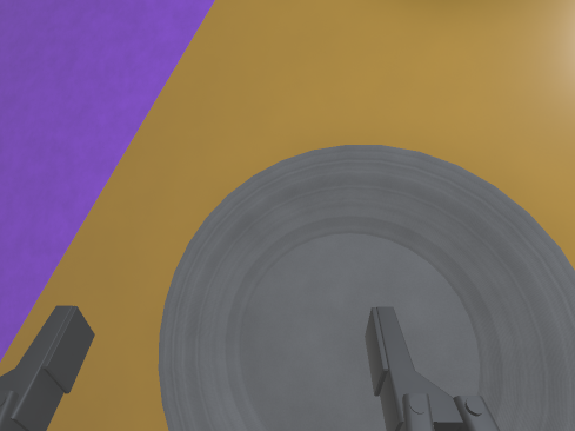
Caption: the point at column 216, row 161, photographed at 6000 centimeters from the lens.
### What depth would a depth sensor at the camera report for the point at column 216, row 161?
About 28.8 centimeters, going by the photo. Is 6000 centimeters a typo?

